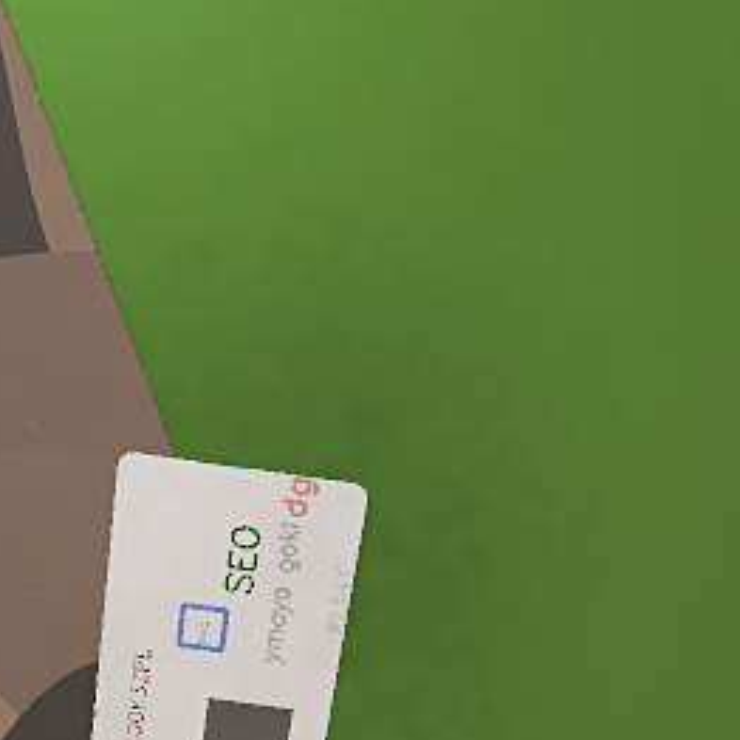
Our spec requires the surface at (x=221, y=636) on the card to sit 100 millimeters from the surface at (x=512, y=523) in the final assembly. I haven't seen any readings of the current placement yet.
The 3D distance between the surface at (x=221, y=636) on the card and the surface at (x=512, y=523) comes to 69 millimeters.
